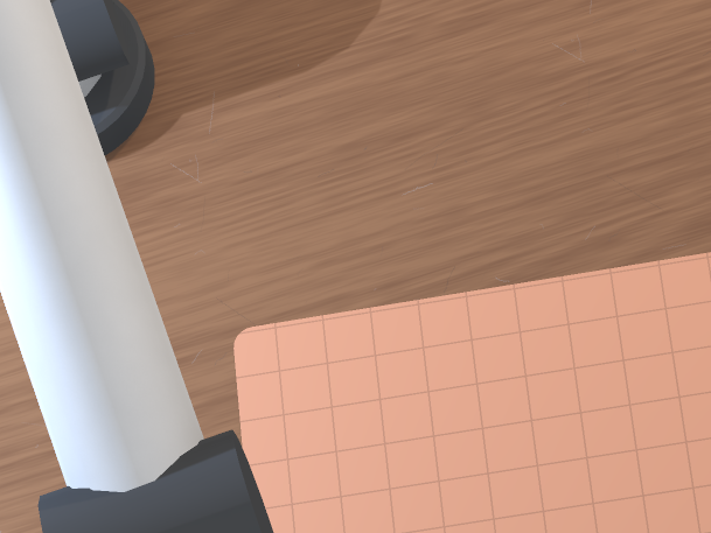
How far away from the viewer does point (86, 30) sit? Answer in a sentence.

Point (86, 30) has a depth from the camera of 220cm.

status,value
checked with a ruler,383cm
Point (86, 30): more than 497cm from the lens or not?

Nope

